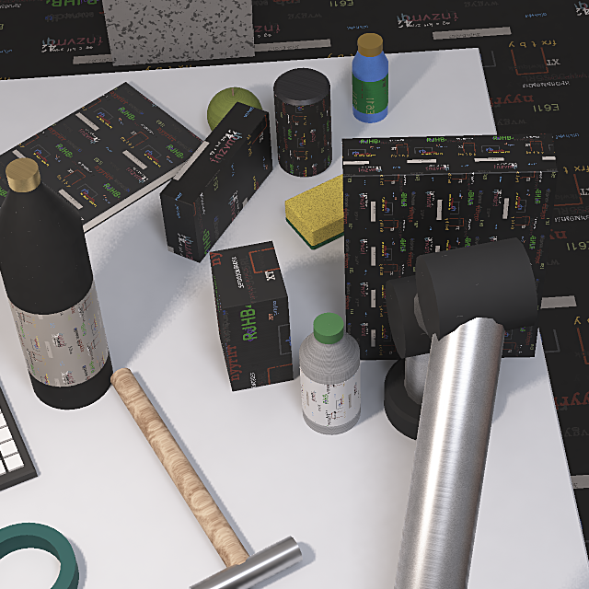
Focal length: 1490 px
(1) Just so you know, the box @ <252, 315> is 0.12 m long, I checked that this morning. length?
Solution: 0.12 m
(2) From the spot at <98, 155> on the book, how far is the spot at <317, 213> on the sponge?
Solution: 0.23 m
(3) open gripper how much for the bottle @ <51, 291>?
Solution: 0.07 m
